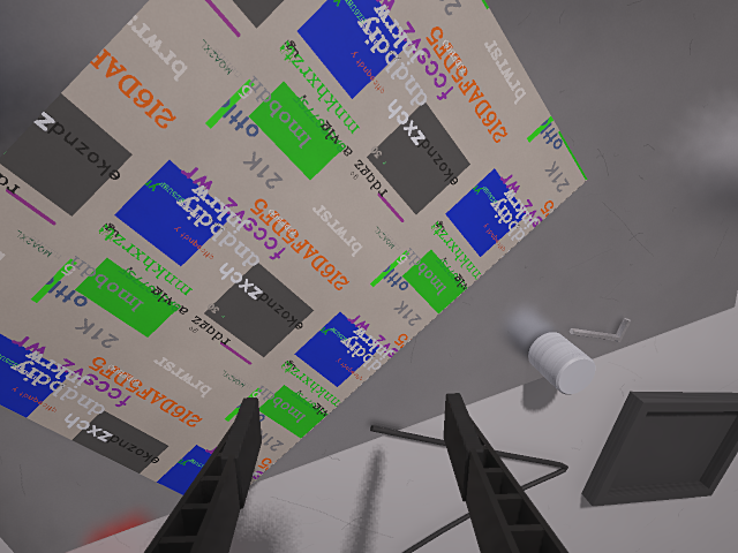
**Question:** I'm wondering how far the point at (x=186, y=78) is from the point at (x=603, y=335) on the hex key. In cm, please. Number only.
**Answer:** 24.7

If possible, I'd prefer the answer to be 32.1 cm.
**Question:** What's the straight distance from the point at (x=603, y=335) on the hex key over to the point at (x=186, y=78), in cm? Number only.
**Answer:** 24.7

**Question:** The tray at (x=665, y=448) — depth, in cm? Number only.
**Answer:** 33

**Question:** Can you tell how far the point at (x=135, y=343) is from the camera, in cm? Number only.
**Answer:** 17.9

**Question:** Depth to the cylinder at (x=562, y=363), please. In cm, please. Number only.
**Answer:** 23.6

